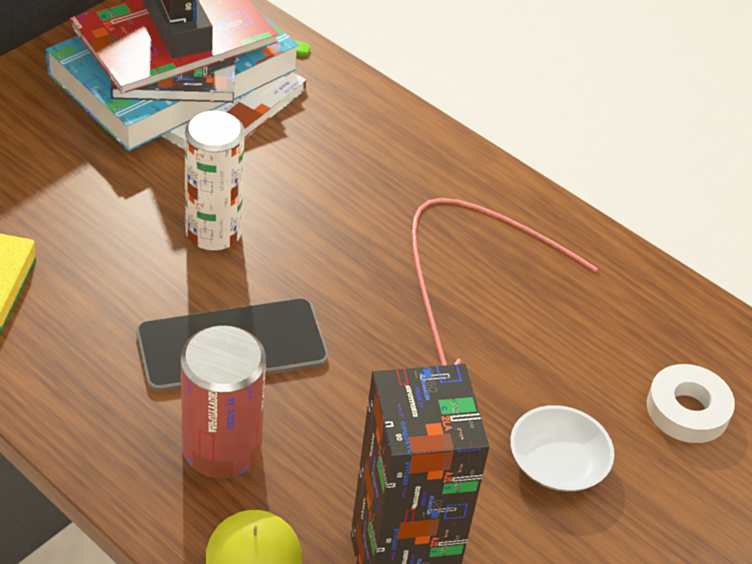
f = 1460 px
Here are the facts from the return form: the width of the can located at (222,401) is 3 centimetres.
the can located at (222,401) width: 3 centimetres.
